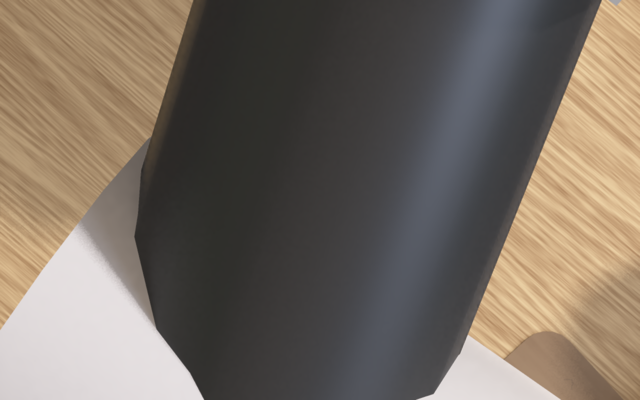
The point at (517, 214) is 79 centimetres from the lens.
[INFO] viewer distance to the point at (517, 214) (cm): 79
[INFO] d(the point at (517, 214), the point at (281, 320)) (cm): 39
